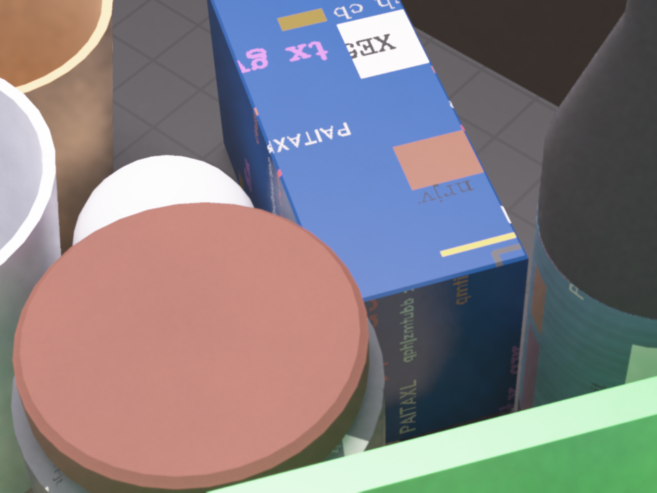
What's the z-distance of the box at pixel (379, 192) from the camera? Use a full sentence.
The distance from the camera to the box at pixel (379, 192) is 458 mm.

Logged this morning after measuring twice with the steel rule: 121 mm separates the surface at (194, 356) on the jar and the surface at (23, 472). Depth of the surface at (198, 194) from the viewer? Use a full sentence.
Seen from the camera, the surface at (198, 194) lies at a depth of 483 mm.

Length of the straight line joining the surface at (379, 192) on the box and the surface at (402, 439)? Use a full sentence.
The surface at (379, 192) on the box and the surface at (402, 439) are 81 mm apart.

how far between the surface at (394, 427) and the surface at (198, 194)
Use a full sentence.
In the real scene, the surface at (394, 427) and the surface at (198, 194) are separated by 90 mm, point to point.

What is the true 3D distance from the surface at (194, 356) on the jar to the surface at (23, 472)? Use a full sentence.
The direct distance between the surface at (194, 356) on the jar and the surface at (23, 472) works out to 121 mm.

